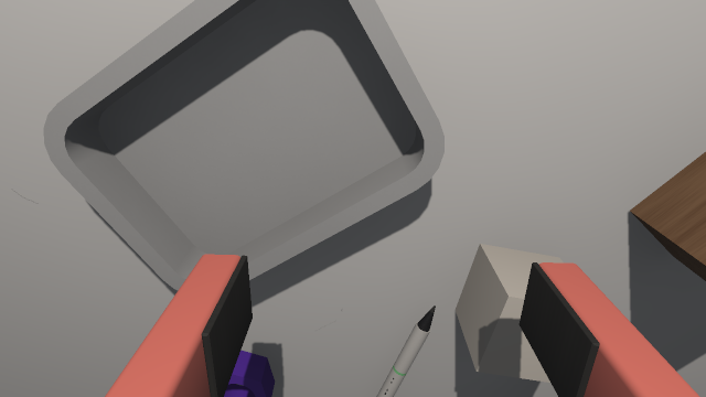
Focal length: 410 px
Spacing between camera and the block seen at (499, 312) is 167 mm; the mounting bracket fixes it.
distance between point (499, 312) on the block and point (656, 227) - 76 mm.
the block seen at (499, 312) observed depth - 167 mm.
